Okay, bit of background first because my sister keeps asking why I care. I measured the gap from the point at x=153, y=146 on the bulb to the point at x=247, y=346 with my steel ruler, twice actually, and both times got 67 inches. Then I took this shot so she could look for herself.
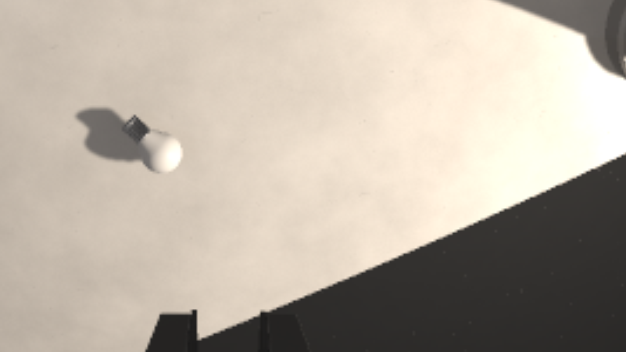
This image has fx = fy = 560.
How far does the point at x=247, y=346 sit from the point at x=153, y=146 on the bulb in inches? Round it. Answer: 67 inches.
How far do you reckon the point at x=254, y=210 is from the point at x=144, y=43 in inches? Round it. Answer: Approximately 6 inches.
